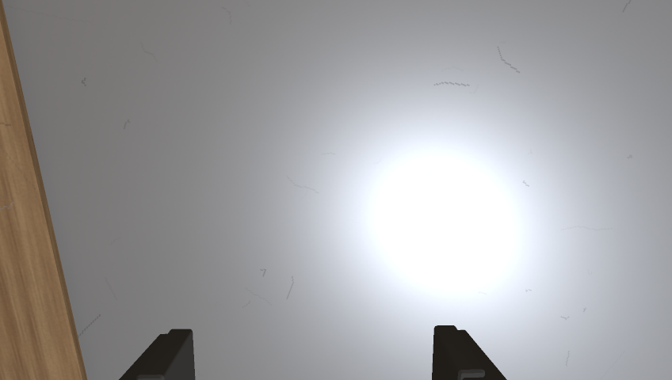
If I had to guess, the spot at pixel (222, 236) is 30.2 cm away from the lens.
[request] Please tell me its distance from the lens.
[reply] Approx. 14 cm.
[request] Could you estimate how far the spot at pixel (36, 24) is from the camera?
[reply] Approx. 11.9 cm.
